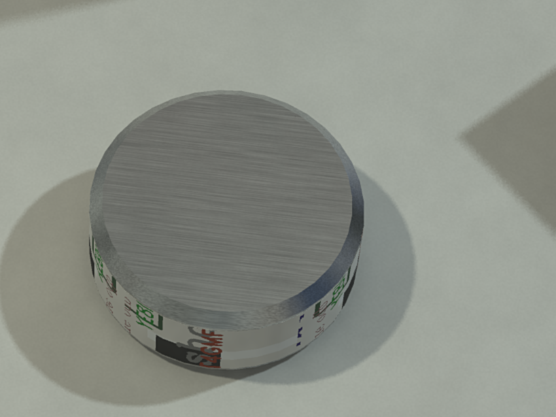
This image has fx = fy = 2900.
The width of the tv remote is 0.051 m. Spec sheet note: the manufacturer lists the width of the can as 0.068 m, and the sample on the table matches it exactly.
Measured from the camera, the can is 0.72 m away.
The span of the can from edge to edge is 0.068 m.
